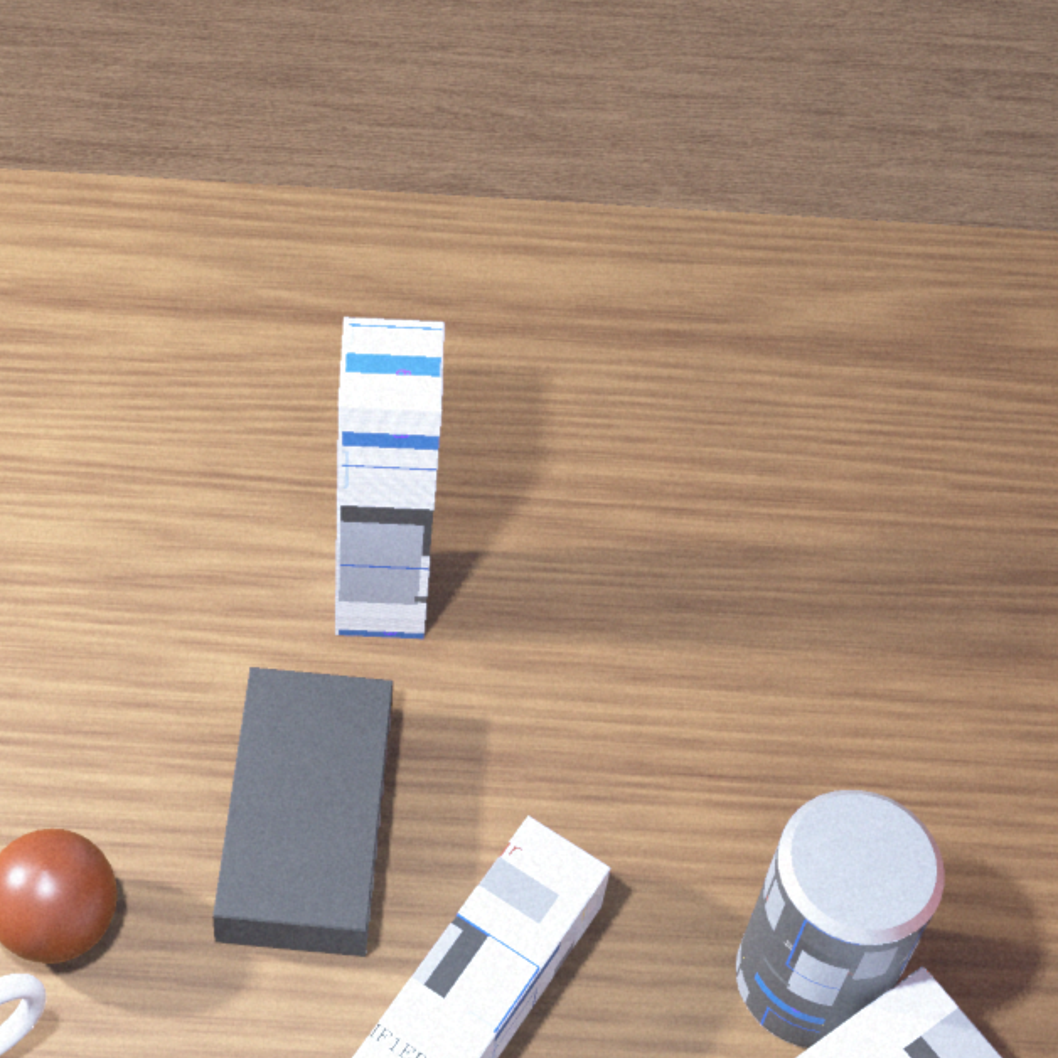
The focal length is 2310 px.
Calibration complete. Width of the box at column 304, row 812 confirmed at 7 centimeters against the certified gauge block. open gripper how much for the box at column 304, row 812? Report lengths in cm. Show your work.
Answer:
Actual size ≈ 7.0 cm (from the question)
No estimate is needed, so the answer is 7.0 cm.
